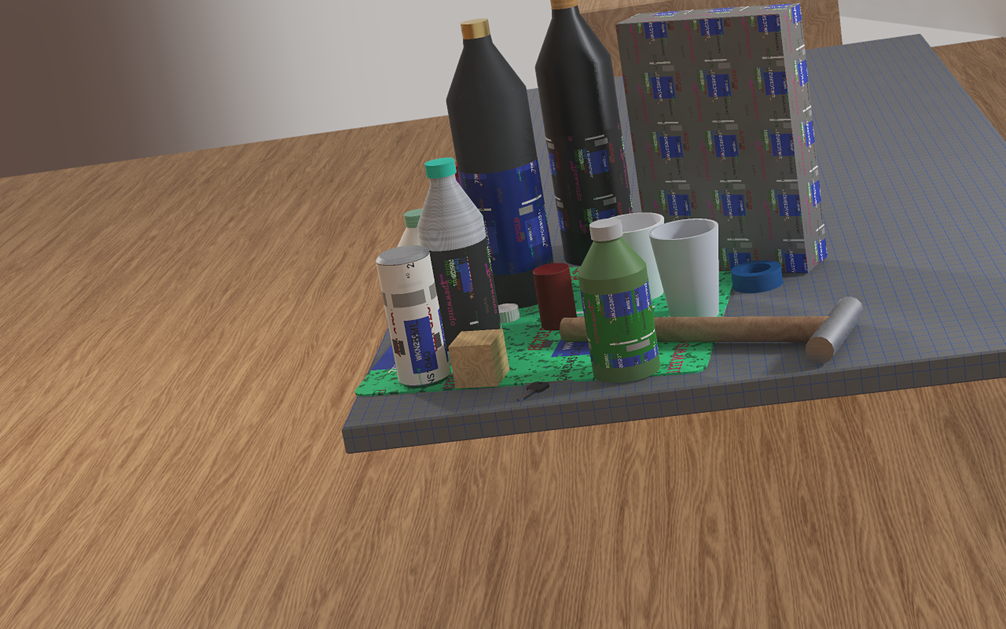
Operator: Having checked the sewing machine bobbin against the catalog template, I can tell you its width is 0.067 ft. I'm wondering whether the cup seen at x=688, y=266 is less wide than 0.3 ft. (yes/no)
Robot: yes
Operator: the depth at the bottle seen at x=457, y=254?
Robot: 5.8 ft
